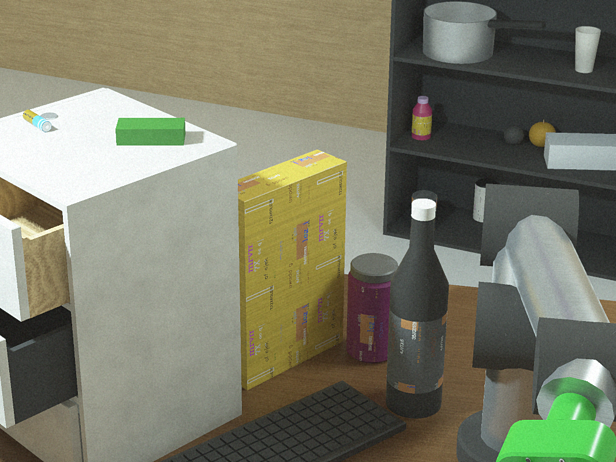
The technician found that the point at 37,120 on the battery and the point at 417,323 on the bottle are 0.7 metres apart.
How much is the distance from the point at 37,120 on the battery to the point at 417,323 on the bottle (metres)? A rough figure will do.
0.7 metres
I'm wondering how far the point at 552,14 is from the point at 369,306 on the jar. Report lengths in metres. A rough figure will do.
around 2.6 metres
